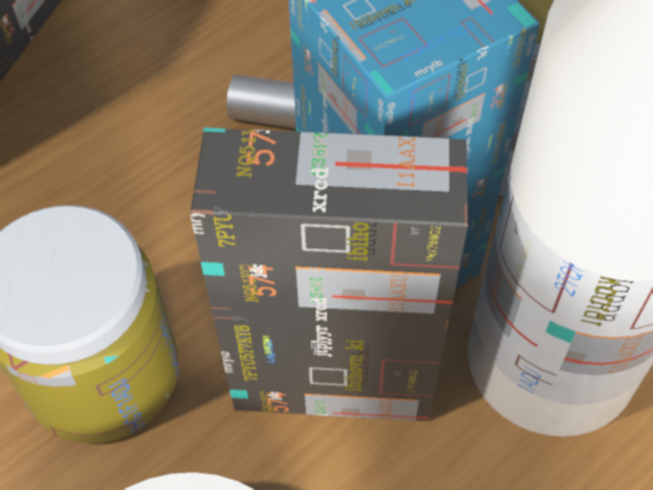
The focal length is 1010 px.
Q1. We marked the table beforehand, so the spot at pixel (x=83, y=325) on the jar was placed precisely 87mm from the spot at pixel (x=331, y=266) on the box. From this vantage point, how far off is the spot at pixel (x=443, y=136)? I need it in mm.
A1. 318mm

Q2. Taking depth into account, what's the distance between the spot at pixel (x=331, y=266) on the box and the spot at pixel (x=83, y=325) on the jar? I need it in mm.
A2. 87mm

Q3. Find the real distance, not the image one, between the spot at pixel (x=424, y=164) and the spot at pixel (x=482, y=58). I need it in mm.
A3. 39mm

